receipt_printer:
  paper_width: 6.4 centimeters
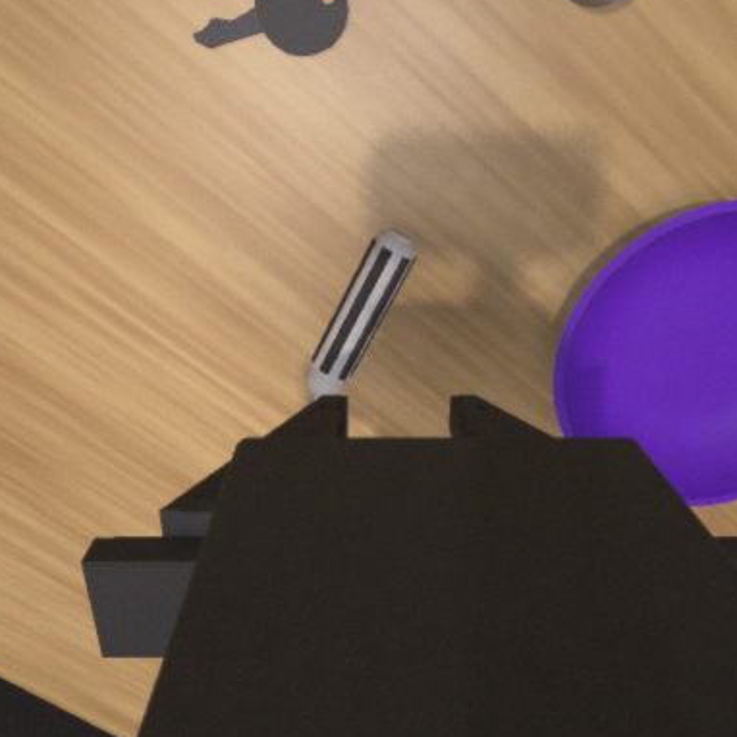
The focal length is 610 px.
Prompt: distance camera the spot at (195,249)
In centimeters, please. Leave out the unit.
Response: 19.5

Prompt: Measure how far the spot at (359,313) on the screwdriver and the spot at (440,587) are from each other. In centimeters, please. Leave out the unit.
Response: 14.2

